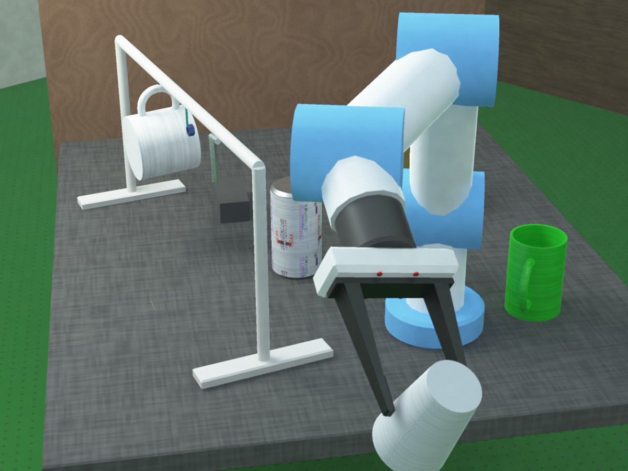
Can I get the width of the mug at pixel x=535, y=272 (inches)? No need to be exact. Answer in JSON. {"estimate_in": 3}
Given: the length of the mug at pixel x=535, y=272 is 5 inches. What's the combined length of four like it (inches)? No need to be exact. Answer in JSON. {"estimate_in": 20}
